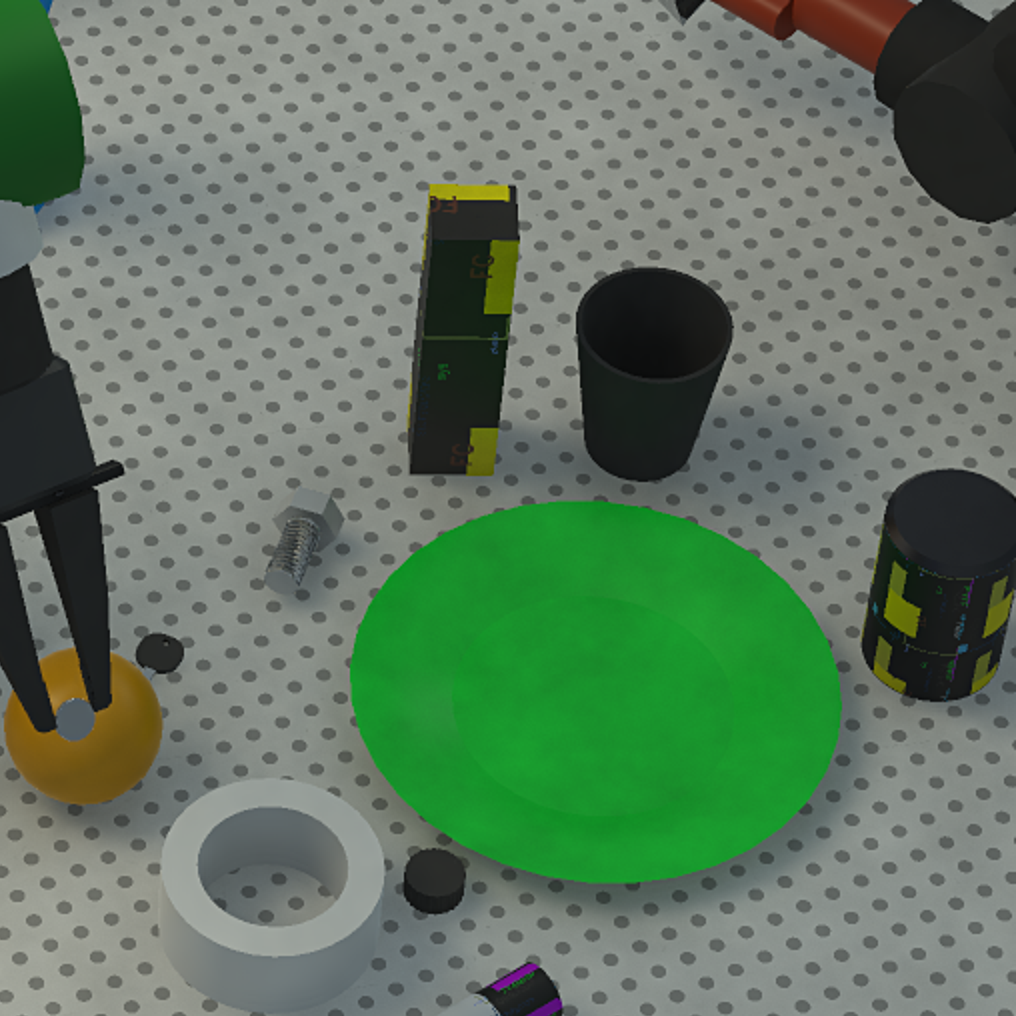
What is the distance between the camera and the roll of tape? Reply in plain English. Depth: 305 centimetres.
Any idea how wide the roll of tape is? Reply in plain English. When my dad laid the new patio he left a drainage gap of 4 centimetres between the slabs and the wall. It measures about 11 centimetres.
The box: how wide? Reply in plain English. Looks like 5 centimetres.
